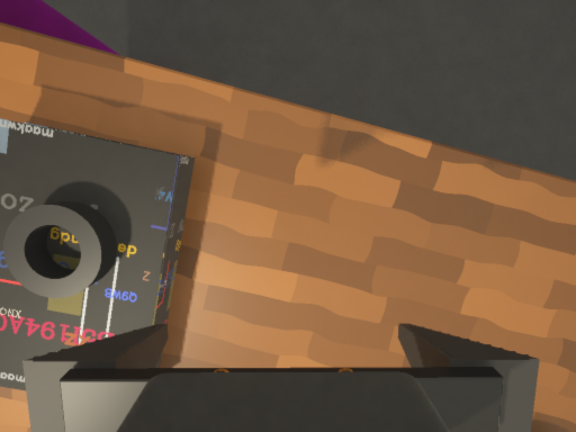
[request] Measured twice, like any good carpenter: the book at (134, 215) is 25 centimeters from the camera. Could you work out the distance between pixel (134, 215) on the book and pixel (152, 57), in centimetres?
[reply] 91.3
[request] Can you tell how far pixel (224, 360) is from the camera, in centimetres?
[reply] 31.2
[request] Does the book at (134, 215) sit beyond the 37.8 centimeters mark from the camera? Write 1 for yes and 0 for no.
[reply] 0
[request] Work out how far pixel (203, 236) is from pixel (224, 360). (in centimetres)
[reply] 11.6
